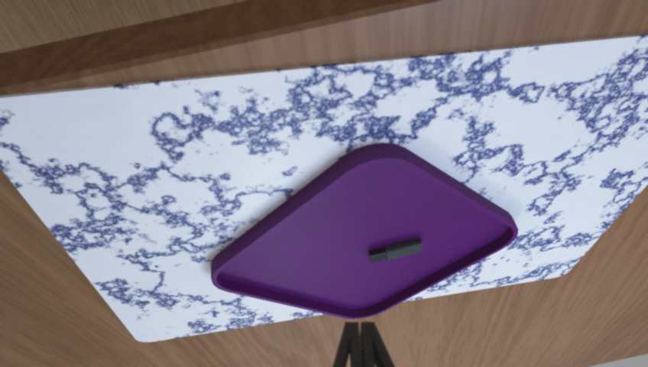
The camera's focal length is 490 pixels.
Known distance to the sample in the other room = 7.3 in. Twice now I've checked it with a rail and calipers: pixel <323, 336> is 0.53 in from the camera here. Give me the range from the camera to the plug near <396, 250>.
13.7 in
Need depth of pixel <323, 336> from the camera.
It looks closer to 19.3 in, so I'd double-check that 0.53 in.
